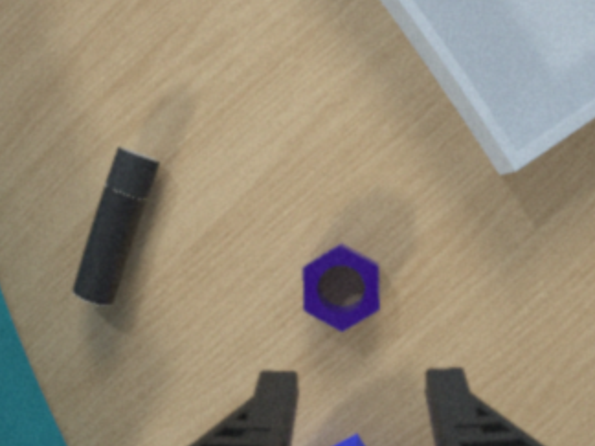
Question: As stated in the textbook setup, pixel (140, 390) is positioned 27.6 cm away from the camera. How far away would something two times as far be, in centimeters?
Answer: 55.2

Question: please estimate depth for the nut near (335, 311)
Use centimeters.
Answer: 24.9

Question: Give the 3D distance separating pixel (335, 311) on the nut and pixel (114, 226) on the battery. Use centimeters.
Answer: 10.3

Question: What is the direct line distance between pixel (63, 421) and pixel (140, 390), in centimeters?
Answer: 5.1

